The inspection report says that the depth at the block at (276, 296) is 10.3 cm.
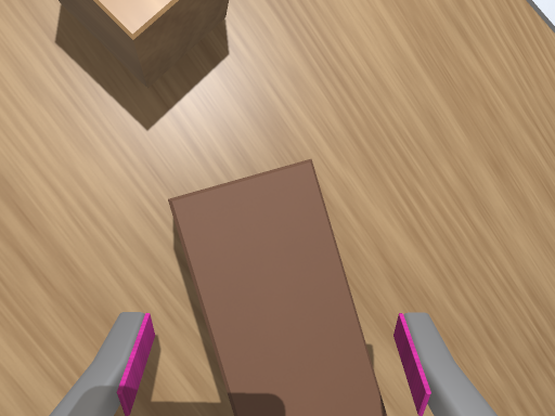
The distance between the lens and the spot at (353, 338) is 10.7 cm.
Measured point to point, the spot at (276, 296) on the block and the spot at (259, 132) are 6.1 cm apart.
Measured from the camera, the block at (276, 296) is 10.3 cm away.
